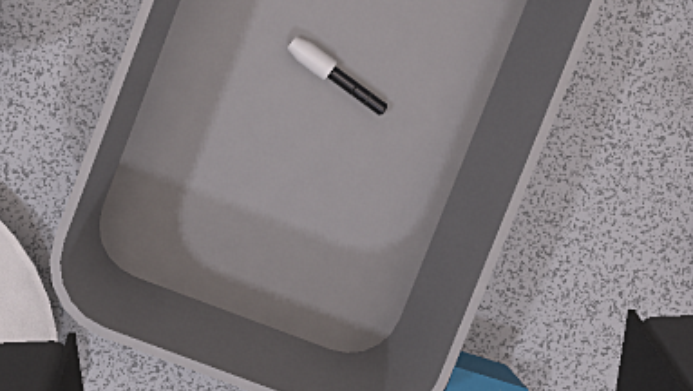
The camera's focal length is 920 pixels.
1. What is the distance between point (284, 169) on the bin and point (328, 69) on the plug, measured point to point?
Around 0.049 m
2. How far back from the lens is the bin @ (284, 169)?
Around 0.411 m
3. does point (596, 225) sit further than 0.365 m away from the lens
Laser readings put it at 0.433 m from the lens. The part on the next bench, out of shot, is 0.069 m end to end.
Yes
